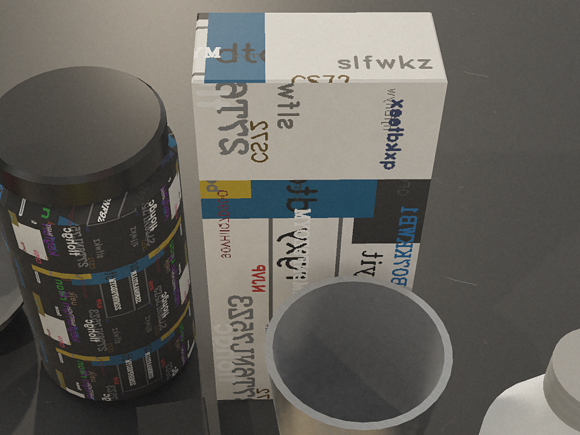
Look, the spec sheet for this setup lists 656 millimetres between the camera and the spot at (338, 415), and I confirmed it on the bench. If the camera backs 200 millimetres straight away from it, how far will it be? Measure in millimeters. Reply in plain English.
That comes to 856 millimetres.
